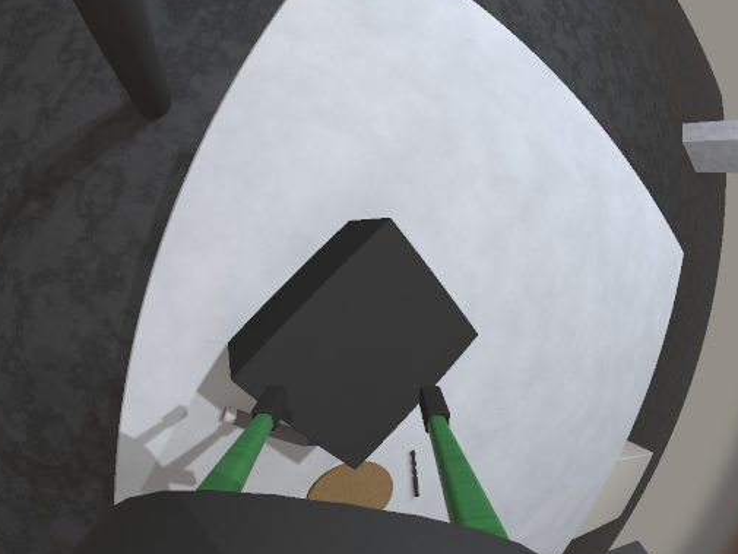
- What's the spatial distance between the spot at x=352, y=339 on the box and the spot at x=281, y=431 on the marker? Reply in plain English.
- Straight-line distance, the spot at x=352, y=339 on the box to the spot at x=281, y=431 on the marker: 5 inches.
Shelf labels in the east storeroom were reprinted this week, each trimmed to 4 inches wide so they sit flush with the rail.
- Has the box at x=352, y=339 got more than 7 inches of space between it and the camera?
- Yes.
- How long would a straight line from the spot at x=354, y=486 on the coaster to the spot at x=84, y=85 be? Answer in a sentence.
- The Euclidean distance from the spot at x=354, y=486 on the coaster to the spot at x=84, y=85 measures 41 inches.
